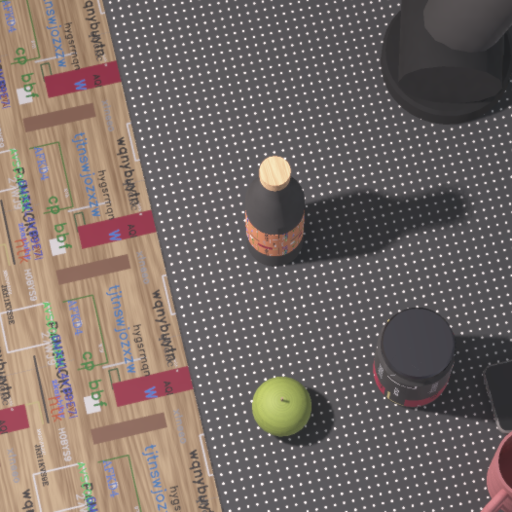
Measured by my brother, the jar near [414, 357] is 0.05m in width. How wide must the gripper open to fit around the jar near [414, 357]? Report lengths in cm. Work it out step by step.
True span ≈ 5.0 cm (as stated)
There's nothing to calculate: the width is 5.0 cm.
